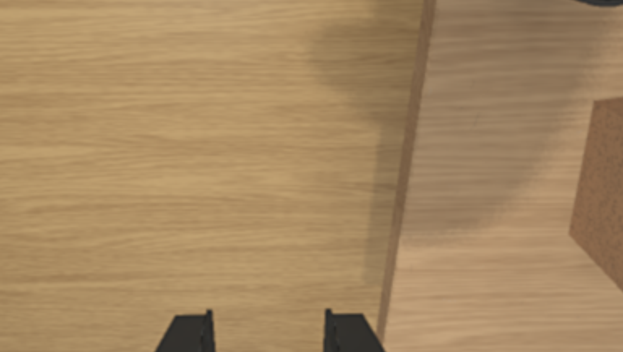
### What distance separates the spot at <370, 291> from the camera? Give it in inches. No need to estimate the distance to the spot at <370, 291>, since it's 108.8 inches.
108.8 inches

